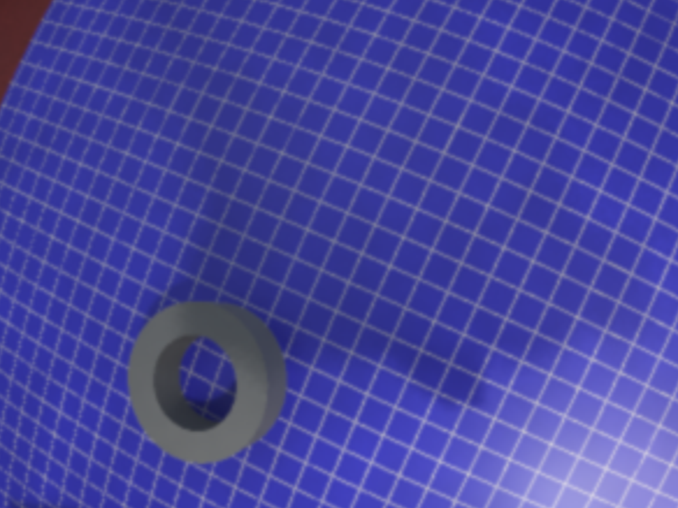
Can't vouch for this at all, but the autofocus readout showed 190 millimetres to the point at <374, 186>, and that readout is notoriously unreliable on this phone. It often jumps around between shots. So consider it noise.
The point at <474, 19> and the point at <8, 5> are 1274 millimetres apart.
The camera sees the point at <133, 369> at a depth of 198 millimetres.
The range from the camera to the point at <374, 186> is 203 millimetres.
